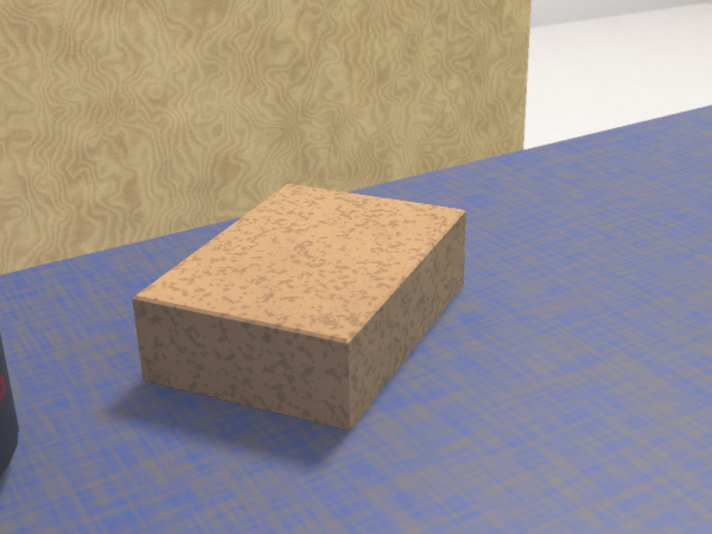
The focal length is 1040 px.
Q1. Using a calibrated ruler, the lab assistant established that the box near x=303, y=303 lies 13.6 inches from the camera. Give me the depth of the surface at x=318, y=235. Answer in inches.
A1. The depth is 15.5 inches.

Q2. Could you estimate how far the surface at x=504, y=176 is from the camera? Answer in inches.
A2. Depth: 21.3 inches.

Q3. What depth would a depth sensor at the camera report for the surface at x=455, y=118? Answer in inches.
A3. The depth is 36.8 inches.

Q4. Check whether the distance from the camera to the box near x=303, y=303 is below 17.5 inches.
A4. Yes

